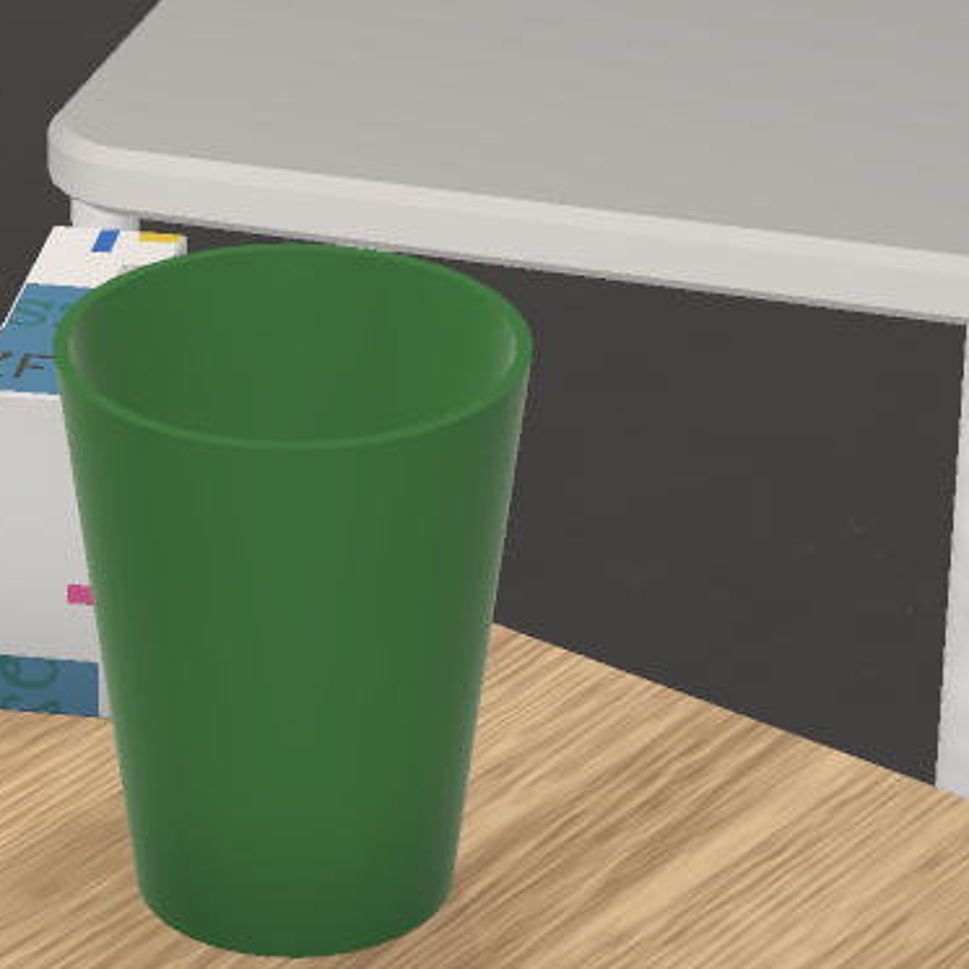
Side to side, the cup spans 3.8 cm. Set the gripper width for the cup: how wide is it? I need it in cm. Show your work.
Actual size ≈ 3.8 cm (from the question)
No estimate is needed, so the answer is 3.8 cm.
